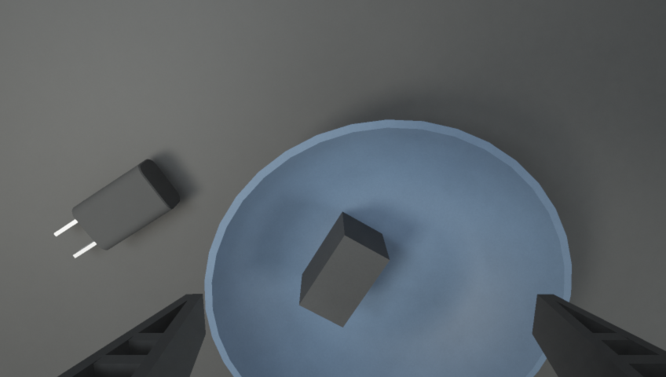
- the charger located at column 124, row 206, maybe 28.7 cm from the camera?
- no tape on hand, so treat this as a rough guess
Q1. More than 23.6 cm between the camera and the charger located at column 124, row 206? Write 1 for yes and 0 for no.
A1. 0

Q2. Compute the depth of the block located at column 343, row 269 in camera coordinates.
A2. 19.9 cm

